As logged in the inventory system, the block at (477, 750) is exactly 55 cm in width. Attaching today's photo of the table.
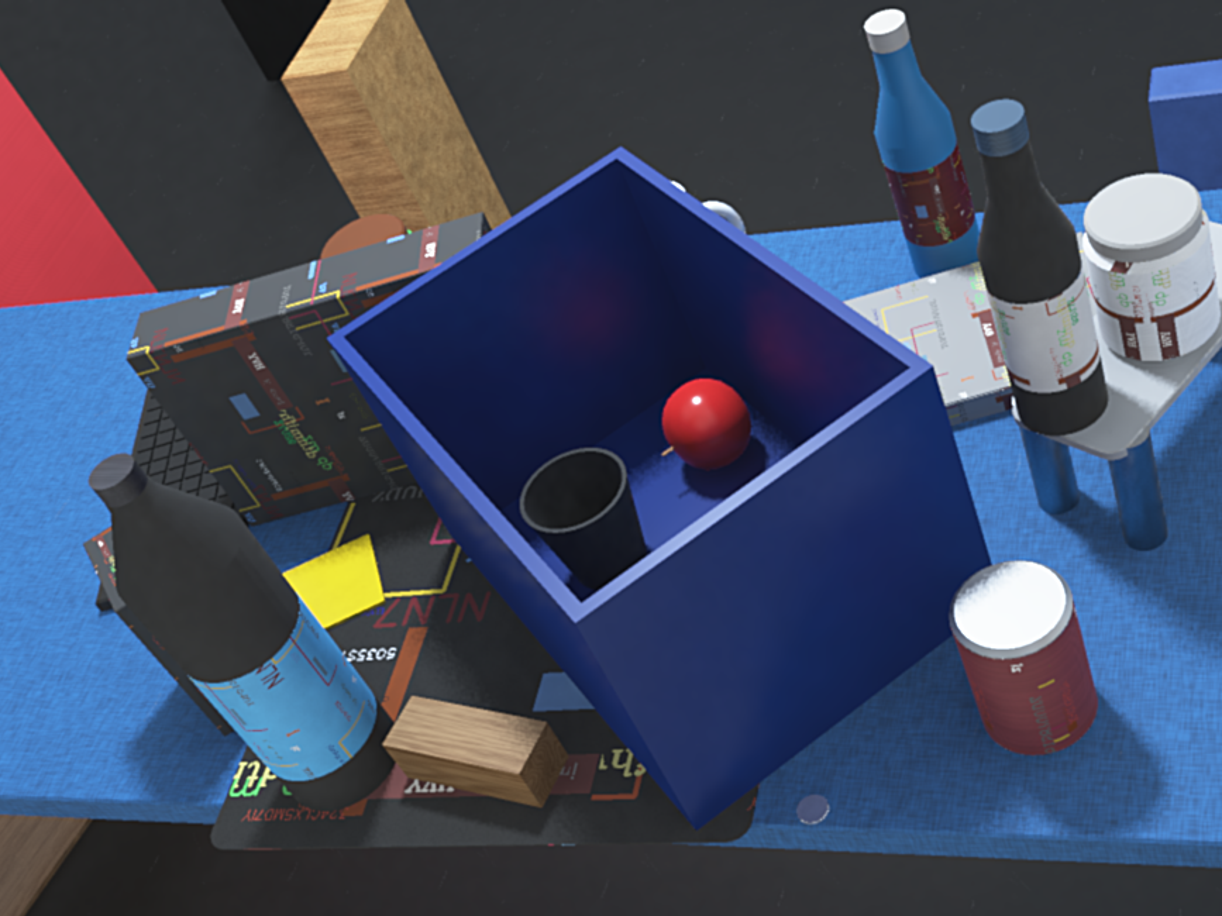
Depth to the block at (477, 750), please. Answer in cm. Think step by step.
55 cm can't be right, so I'll go by the picture.
Actual size ≈ 5.5 cm
Edges: (467, 789), (484, 711)
Size in the image = sqrt((484 - 467)^2 + (789 - 711)^2) = 80 px
Focal length ≈ 1690 px
Depth = focal length * actual size / size in the image = 1690 * 5.5 / 80 = 116.2 cm
